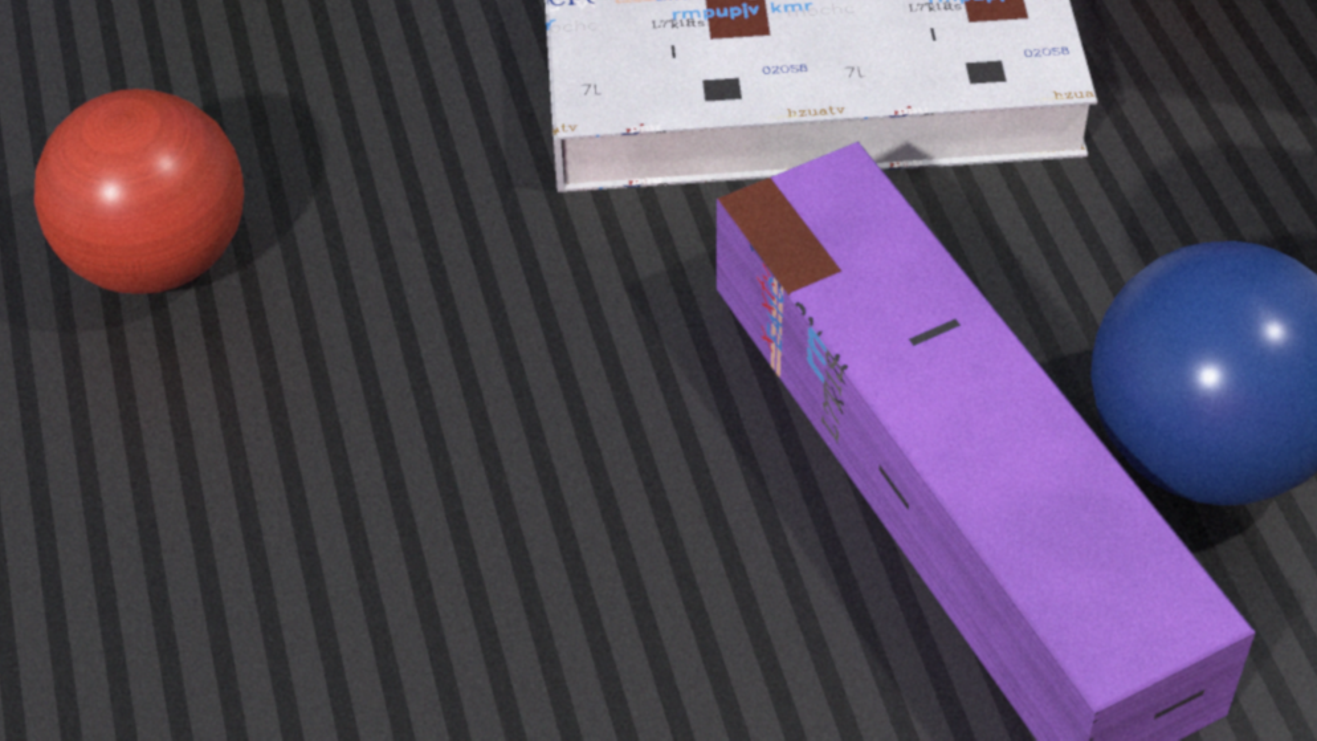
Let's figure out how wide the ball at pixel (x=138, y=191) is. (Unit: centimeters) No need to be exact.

6 centimeters

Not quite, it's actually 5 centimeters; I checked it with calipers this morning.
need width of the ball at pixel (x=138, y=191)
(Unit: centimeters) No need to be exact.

5 centimeters

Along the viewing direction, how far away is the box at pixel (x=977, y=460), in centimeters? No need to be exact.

51 centimeters

